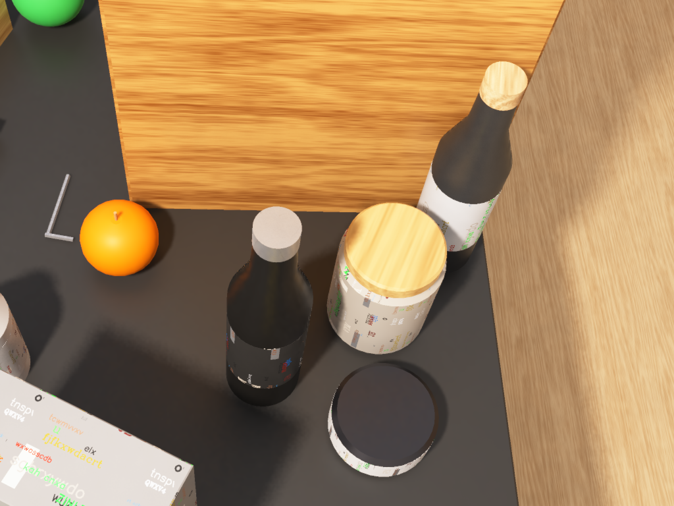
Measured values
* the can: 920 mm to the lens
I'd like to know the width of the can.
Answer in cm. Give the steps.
Depth = 92.0 cm (your figure)
Endpoints: (334, 396), (431, 444)
Size in the image = √((431 − 334)² + (444 − 396)²) = 108 px
Focal length ≈ 930 px
Physical size = depth × size in the image ÷ focal length = 92.0 × 108 ÷ 930 = 10.7 cm
